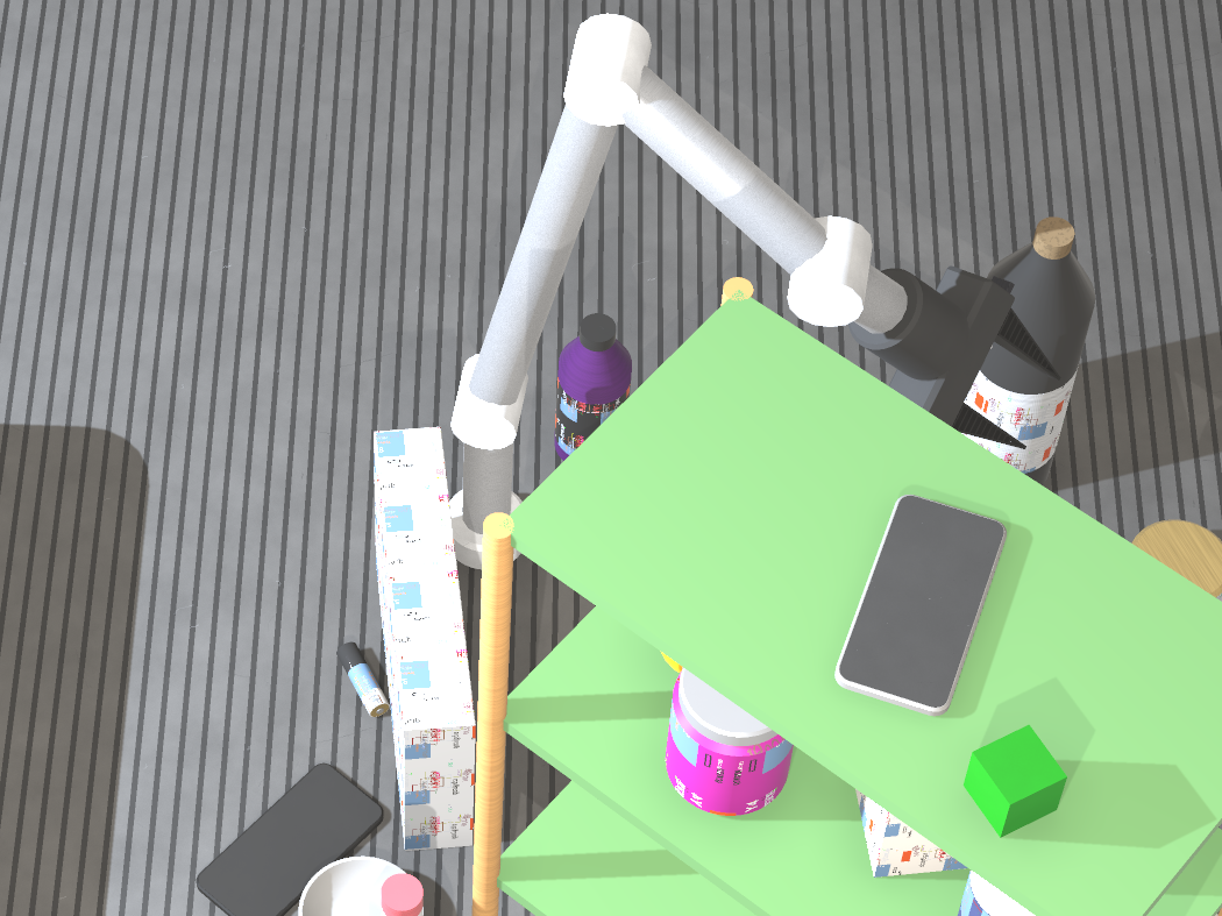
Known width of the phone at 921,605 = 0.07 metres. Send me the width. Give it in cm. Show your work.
True size ~ 7.0 cm (as stated)
So the width is 7.0 cm.
